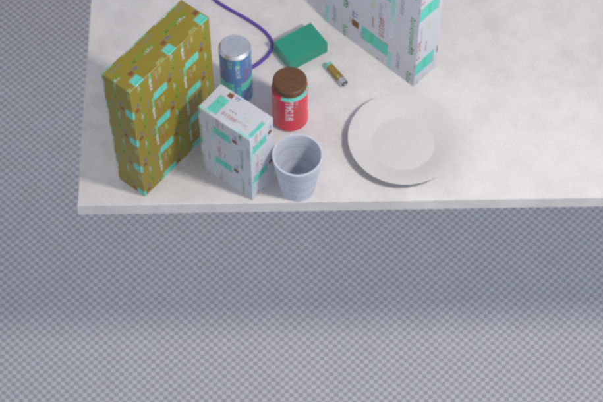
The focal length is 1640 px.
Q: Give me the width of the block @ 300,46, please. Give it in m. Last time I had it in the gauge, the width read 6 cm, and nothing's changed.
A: 0.06 m
